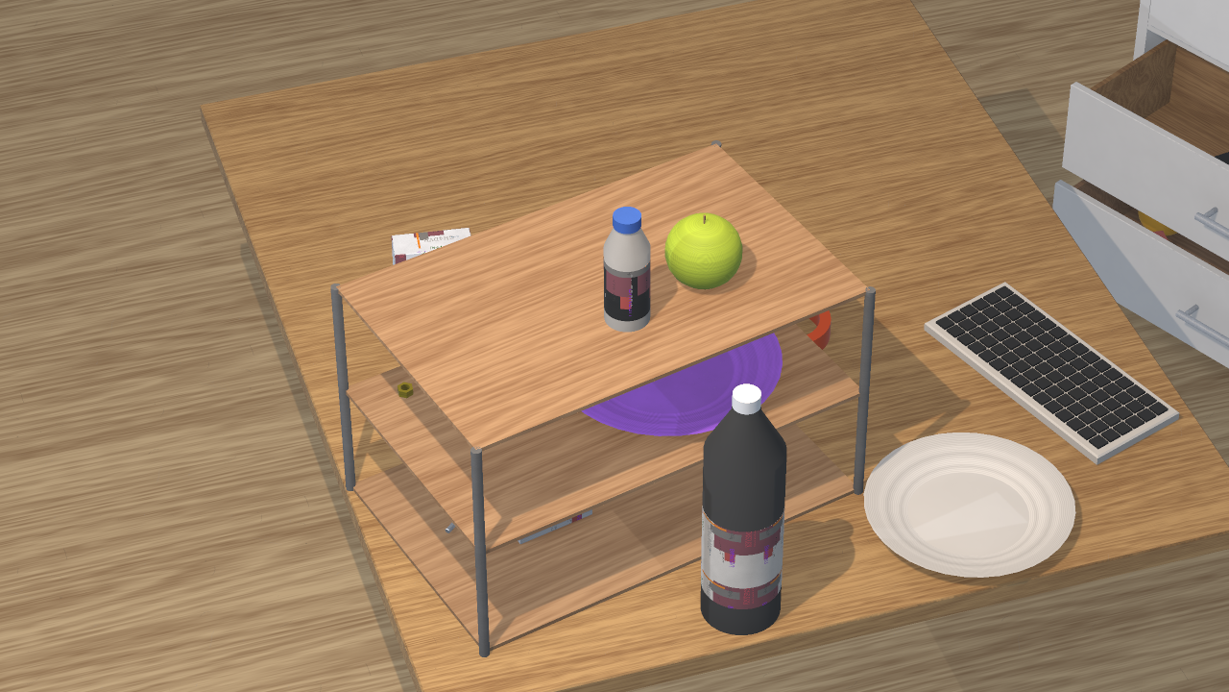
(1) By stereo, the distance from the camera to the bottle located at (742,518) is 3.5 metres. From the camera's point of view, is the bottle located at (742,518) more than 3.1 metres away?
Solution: yes
